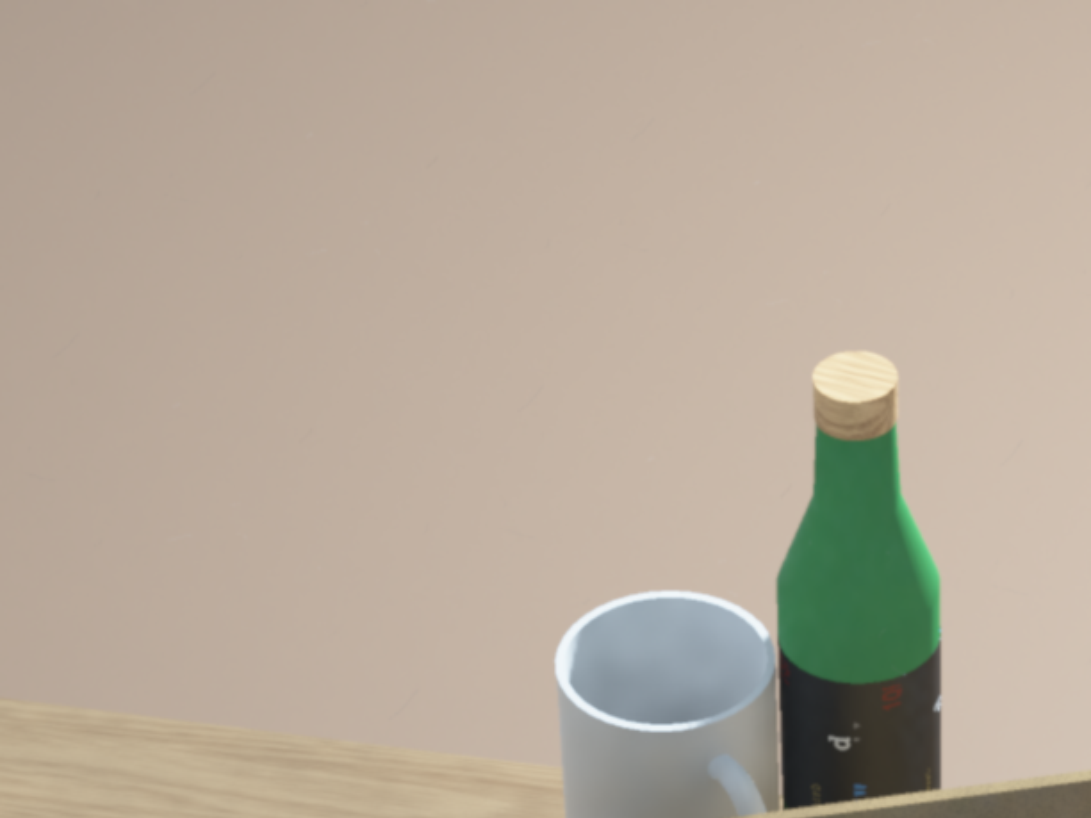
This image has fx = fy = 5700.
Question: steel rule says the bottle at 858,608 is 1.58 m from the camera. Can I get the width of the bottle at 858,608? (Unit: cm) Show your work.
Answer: Depth = 158.0 cm (your figure)
Opposite edges: (778, 581), (940, 578)
Size in pixels = sqrt((940 - 778)^2 + (581 - 578)^2) = 162 px
Physical size = depth * size in pixels / focal length = 158.0 * 162 / 5700 = 4.5 cm
